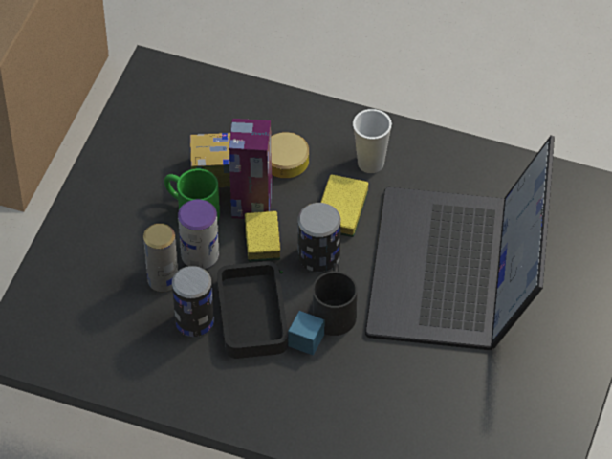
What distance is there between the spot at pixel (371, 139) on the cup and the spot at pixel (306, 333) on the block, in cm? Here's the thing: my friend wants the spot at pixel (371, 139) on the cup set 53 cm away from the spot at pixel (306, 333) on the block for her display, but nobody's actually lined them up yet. 39
